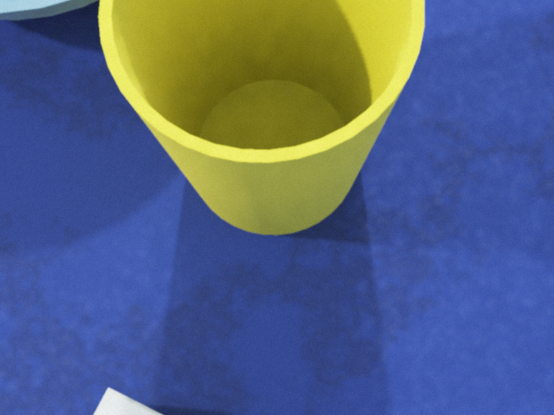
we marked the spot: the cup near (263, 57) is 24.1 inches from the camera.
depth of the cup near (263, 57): 24.1 inches.
